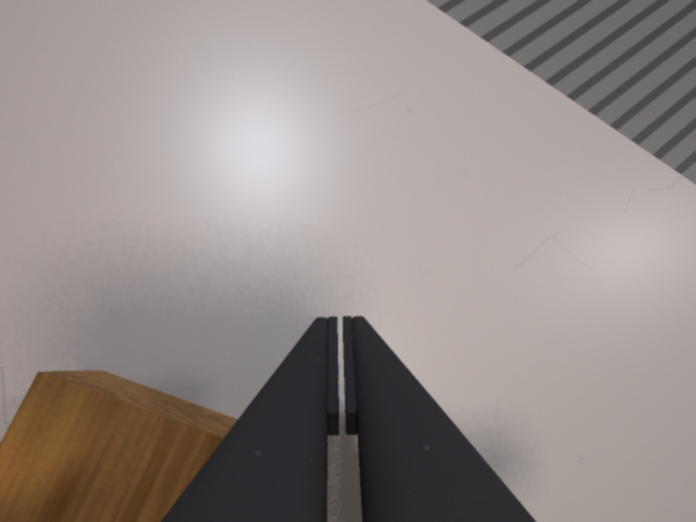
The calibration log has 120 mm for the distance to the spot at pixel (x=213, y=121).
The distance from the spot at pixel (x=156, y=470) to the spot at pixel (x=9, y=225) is 72 mm.
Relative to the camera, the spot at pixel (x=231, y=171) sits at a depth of 118 mm.
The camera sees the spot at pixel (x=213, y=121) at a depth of 120 mm.
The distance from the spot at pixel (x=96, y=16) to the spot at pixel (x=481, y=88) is 108 mm.
